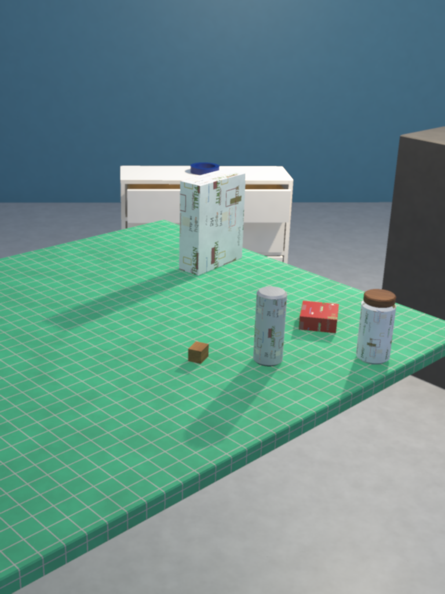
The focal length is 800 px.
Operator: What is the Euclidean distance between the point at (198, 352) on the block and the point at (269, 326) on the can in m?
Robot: 0.14 m
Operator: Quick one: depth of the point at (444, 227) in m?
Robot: 2.73 m
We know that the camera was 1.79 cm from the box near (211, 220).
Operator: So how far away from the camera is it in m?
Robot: It looks closer to 1.79 m, so I'd double-check that 1.79 cm.
